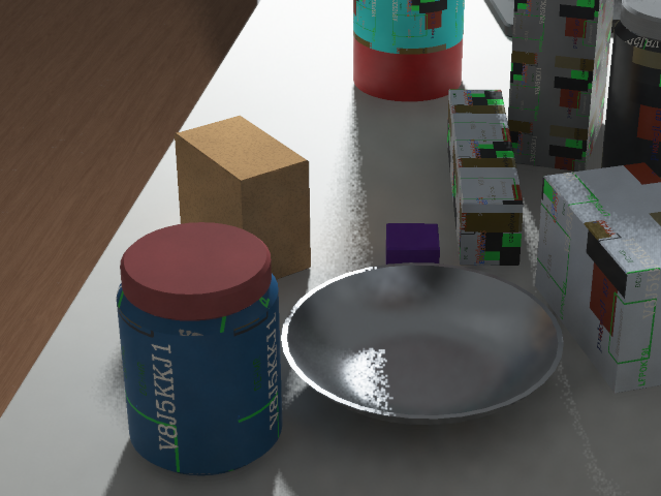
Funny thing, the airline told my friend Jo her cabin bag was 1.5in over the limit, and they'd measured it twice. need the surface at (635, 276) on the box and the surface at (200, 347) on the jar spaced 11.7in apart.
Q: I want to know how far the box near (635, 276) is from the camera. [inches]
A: Close to 30.1in.
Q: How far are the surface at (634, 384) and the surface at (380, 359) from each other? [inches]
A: Around 5.6in.
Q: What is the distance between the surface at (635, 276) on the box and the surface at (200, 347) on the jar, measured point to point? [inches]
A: It's about 9.3in.
